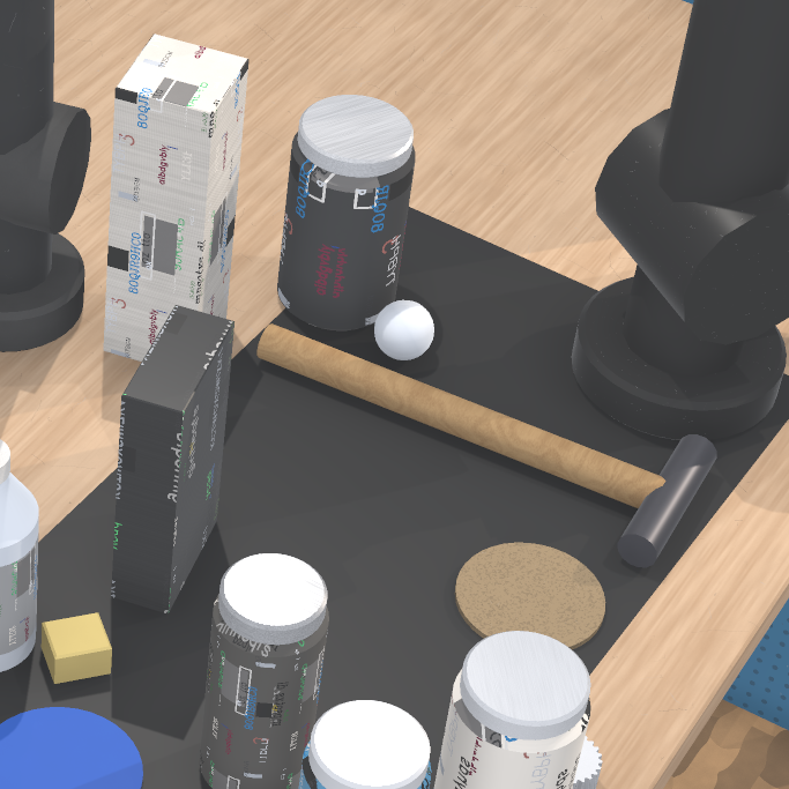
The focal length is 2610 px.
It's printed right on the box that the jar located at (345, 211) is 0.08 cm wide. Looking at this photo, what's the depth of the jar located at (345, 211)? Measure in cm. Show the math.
0.08 cm can't be right, so I'll go by the picture.
True size ≈ 8.1 cm
Edges: (285, 204), (405, 221)
Size in pixels = sqrt((405 - 285)^2 + (221 - 204)^2) = 121 px
Depth = focal length * true size / size in pixels = 2610 * 8.1 / 121 = 174.7 cm
